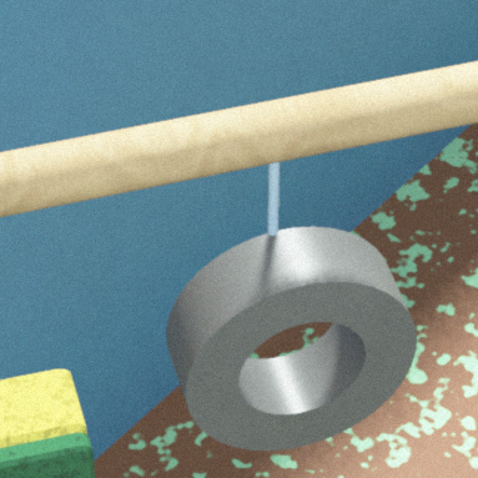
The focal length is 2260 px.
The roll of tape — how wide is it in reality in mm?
56 millimeters
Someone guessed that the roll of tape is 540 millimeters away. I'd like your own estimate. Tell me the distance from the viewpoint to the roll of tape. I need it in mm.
525 millimeters
